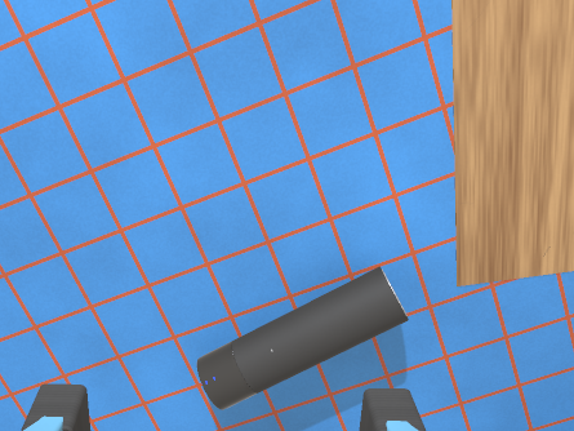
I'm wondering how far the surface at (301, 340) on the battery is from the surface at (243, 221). About 4 cm.
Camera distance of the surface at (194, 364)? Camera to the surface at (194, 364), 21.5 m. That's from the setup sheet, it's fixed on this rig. That 21.5 m doesn't fit this picture. I'd estimate 21.5 cm.
